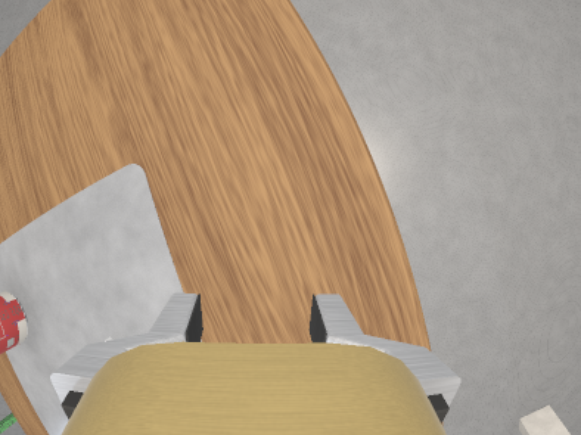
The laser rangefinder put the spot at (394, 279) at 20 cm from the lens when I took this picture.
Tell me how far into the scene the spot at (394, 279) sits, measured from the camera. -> 20 cm
